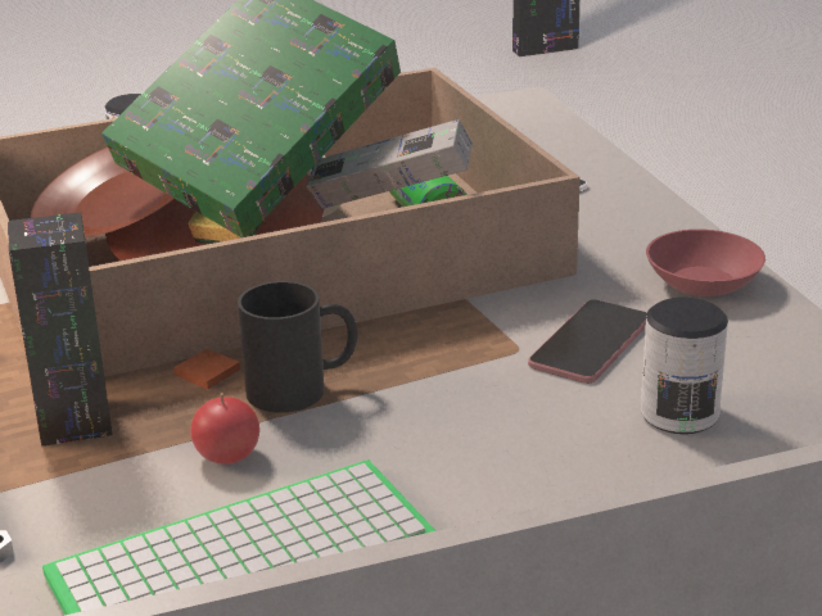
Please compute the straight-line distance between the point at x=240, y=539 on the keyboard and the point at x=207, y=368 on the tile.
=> 0.3 meters.
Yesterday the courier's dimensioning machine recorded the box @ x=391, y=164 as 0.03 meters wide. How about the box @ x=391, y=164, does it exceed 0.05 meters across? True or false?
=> False.
